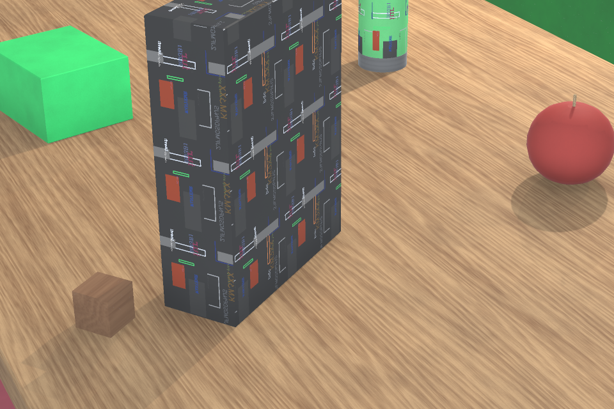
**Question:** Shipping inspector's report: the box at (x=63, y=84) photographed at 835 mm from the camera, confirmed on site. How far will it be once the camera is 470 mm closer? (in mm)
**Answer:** It works out to 365 mm.

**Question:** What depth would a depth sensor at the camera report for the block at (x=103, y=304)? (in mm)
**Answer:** Depth: 631 mm.

